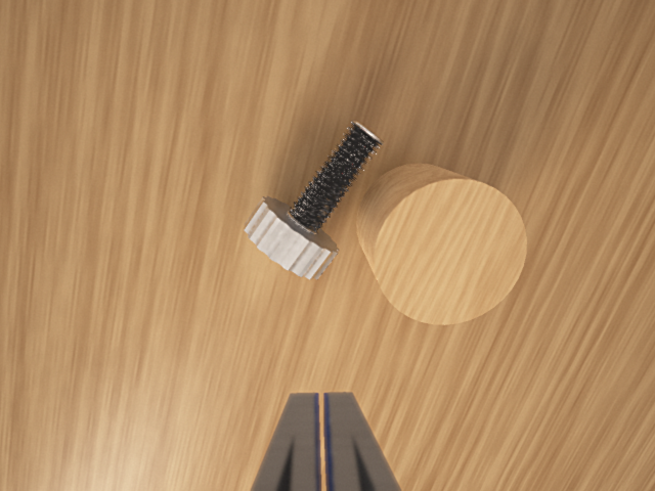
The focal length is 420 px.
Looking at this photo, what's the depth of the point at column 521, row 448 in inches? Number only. 9.3
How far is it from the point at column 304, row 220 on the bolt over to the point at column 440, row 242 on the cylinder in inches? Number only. 2.1
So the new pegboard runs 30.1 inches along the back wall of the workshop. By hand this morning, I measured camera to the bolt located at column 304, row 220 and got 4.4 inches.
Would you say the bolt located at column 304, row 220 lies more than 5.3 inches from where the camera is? no
